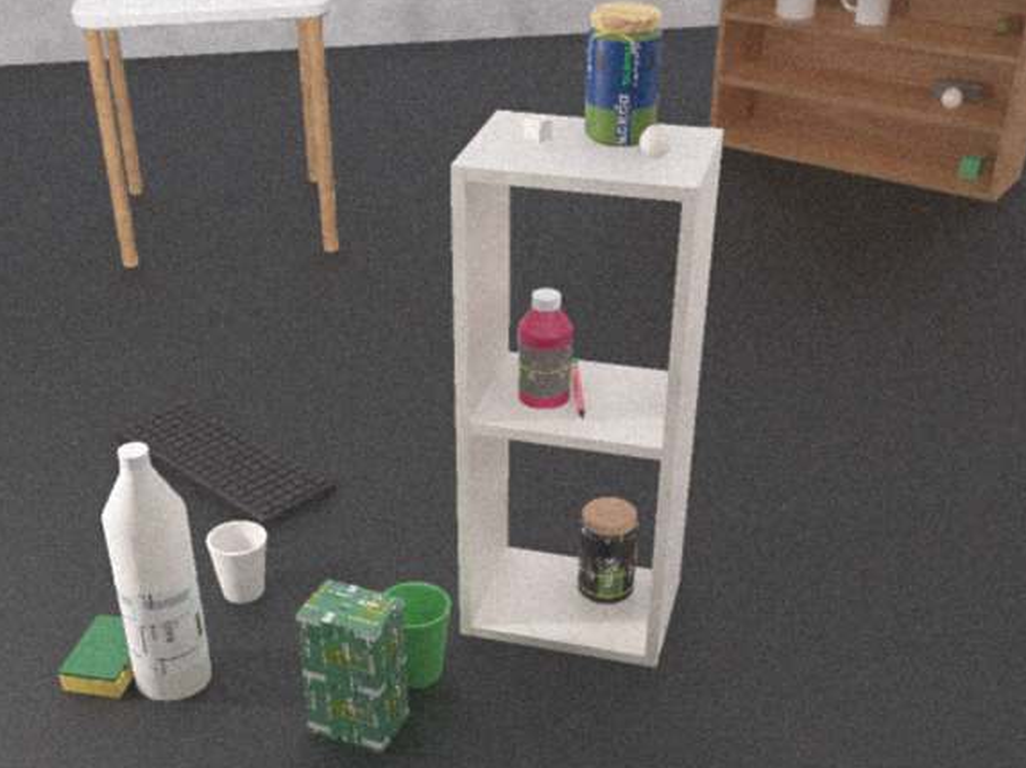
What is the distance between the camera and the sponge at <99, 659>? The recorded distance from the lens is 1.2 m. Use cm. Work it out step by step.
Depth ≈ 120.0 cm (from the question)
Answer: 120.0 cm
